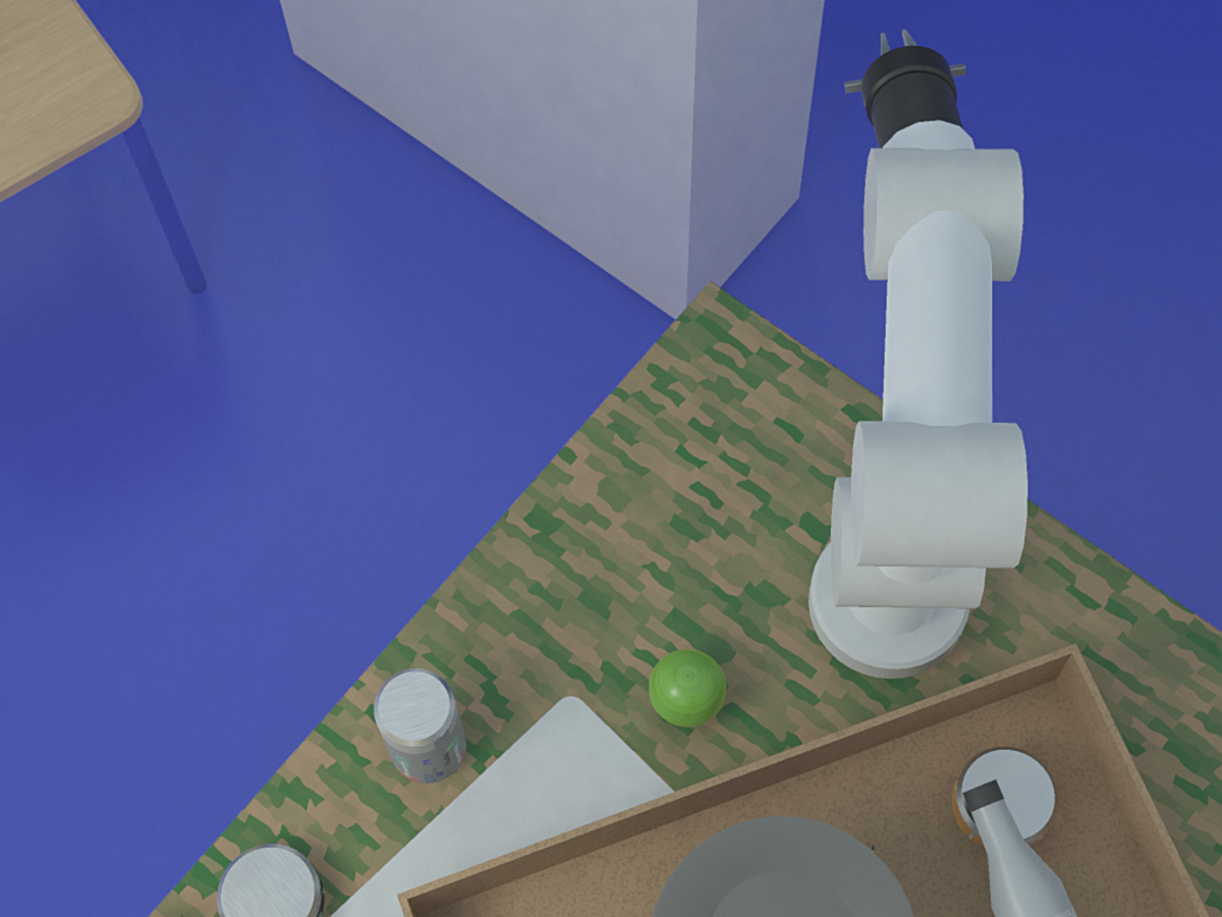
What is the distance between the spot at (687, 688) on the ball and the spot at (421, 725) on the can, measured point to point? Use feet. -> 0.8
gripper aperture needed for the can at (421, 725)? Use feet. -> 0.2
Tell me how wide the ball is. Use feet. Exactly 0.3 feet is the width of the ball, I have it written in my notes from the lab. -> 0.3
